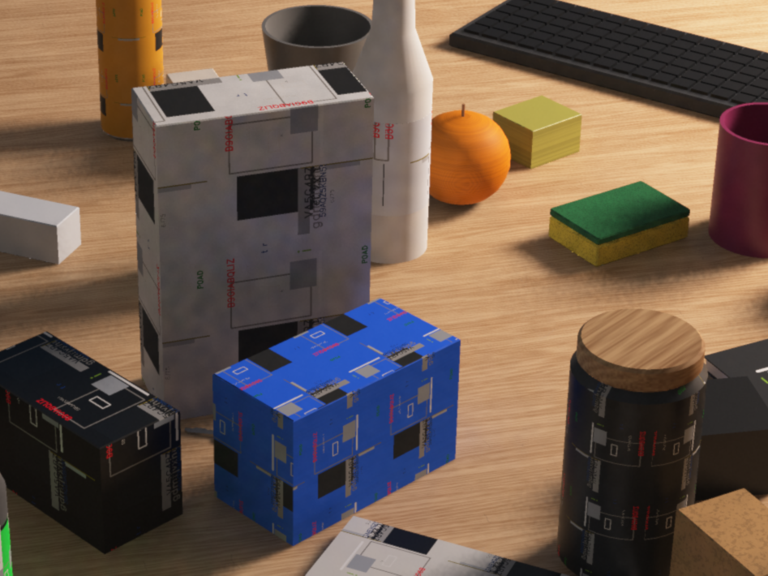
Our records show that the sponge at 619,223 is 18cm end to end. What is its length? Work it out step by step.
Actual span ≈ 18.0 cm (as stated)
So the length is 18.0 cm.
